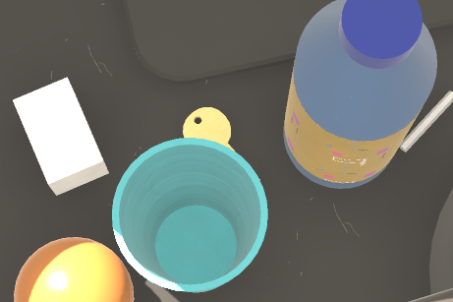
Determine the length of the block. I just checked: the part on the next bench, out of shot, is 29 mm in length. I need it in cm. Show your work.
Depth: about 62.5 cm
Edges: (40, 89), (80, 184)
Apparent size = sqrt((80 - 40)^2 + (184 - 89)^2) = 103 px
Focal length: about 1270 px
Physical size = depth * apparent size / focal length = 62.5 * 103 / 1270 = 5.1 cm
